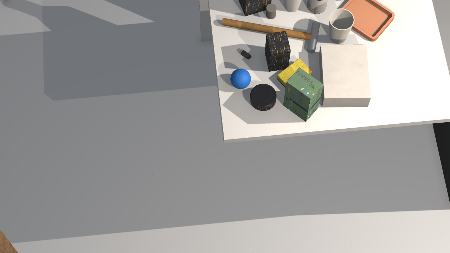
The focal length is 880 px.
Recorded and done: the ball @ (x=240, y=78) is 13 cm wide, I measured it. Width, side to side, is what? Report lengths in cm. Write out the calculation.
Real size ≈ 13.0 cm (given)
So the width is 13.0 cm.
